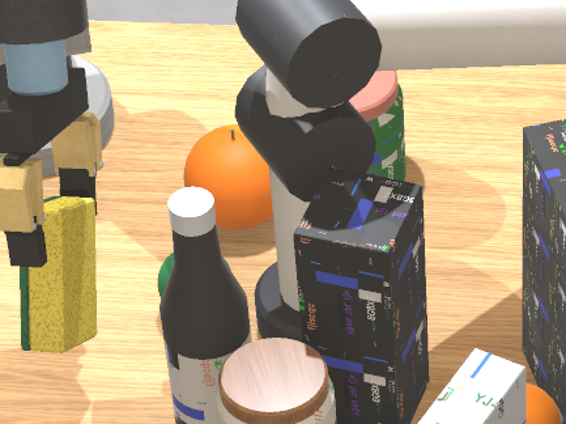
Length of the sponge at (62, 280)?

0.11 meters

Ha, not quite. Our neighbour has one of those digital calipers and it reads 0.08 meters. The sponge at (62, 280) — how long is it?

0.08 meters

